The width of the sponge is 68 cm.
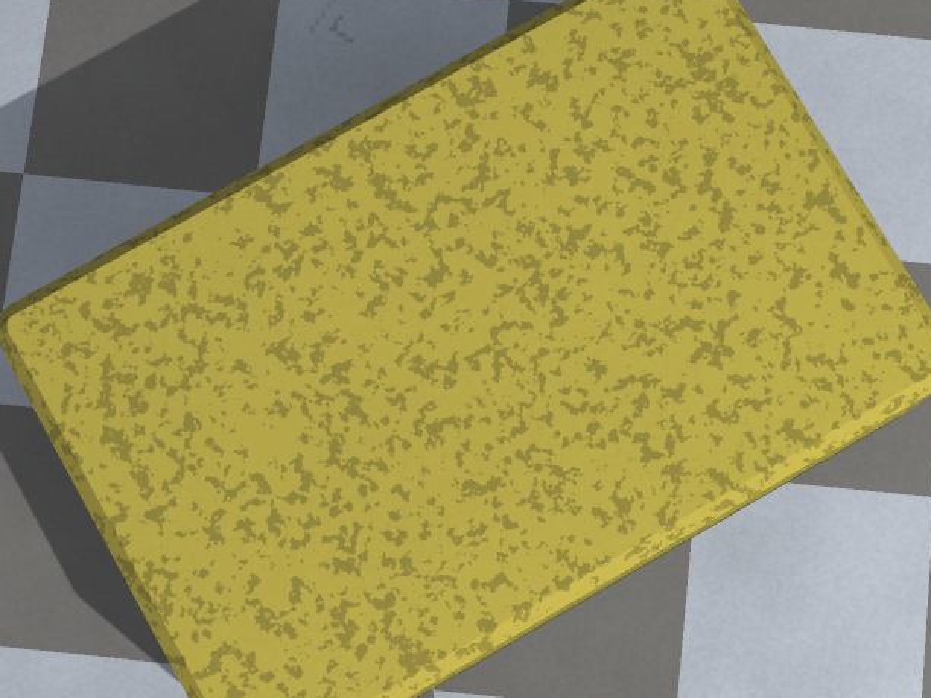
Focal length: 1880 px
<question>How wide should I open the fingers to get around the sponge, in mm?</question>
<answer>I think there's been a mix-up: it looks like 68 mm, not 68 cm.</answer>
